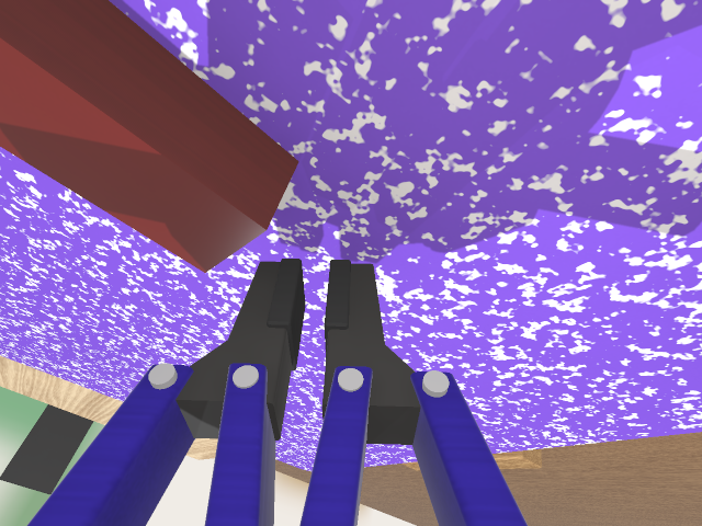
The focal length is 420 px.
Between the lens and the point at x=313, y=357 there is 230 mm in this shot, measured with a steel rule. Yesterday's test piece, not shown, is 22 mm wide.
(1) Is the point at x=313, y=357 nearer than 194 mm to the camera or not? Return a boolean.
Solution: False
